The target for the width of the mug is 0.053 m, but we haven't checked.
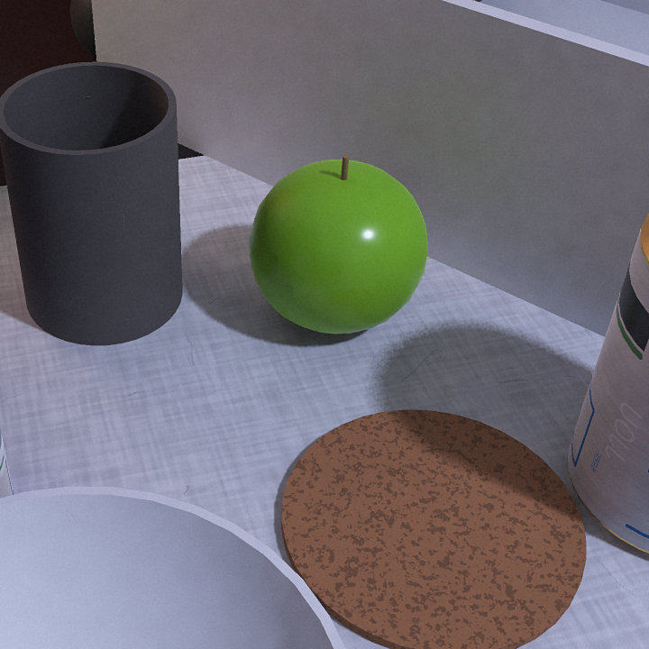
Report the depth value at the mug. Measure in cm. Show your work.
Real size ≈ 6.5 cm
Edges: (11, 207), (178, 200)
Size in the image = √((178 − 11)² + (207 − 200)²) = 167 px
Focal length ≈ 1060 px
Depth = focal length × real size ÷ size in the image = 1060 × 6.5 ÷ 167 = 41.3 cm
